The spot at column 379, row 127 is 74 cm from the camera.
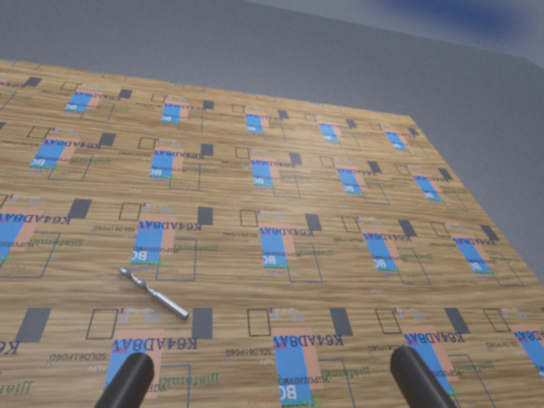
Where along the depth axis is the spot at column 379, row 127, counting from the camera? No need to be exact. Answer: 74 cm.
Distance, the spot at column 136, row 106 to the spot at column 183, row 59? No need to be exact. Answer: 169 cm.
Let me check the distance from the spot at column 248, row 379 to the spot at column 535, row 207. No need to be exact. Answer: 192 cm.
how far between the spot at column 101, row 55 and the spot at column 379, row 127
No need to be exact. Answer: 180 cm.
